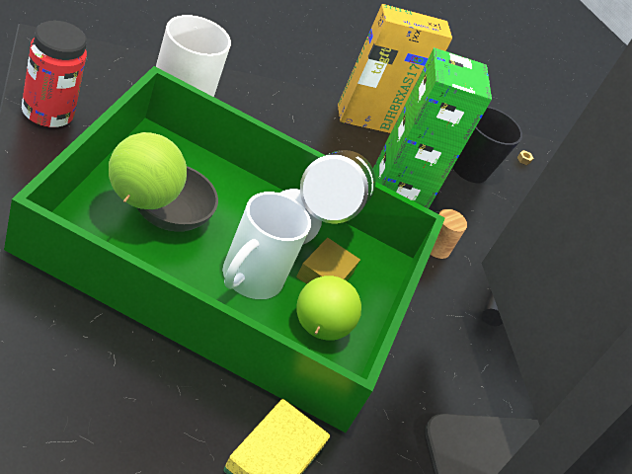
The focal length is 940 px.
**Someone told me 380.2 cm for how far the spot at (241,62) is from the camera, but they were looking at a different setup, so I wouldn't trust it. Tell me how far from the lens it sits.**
The camera is separated from the spot at (241,62) by 294.2 cm.

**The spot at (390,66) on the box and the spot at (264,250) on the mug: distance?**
Straight-line distance, the spot at (390,66) on the box to the spot at (264,250) on the mug: 40 cm.

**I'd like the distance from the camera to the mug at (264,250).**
In camera coordinates, the mug at (264,250) has a depth of 98.3 cm.

